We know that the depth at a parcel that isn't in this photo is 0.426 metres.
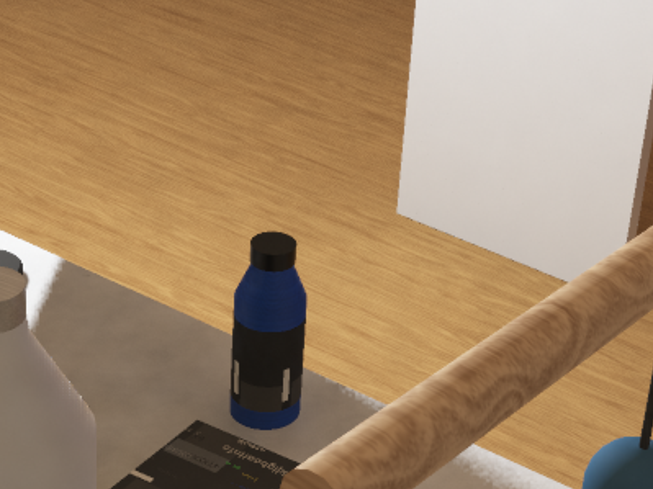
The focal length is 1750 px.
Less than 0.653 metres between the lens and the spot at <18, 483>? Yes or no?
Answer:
No.
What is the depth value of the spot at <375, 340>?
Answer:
About 2.584 metres.
